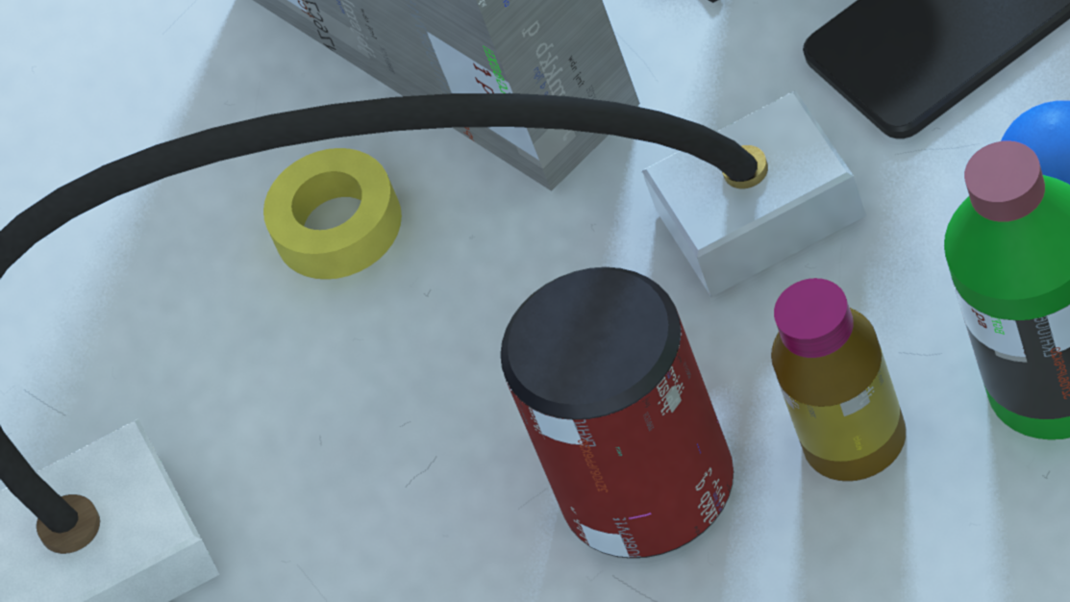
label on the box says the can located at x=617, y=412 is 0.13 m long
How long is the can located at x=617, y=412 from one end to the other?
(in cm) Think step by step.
Actual size = 13.0 cm (as stated)
No estimate is needed, so the answer is 13.0 cm.
